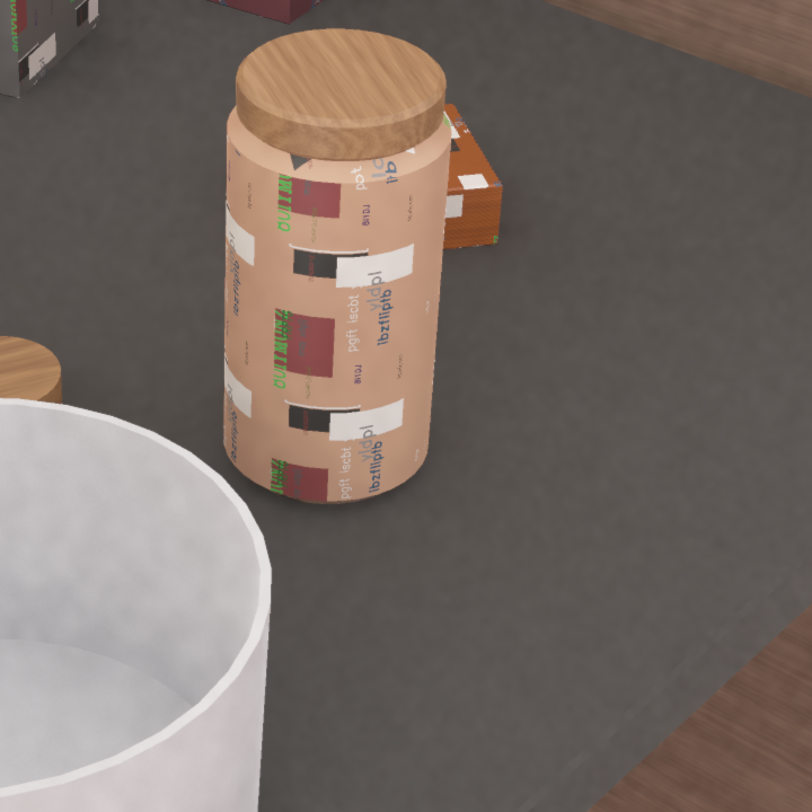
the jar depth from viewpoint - 74.2 cm
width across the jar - 7.1 cm
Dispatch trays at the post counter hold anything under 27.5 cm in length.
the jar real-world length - 16.2 cm
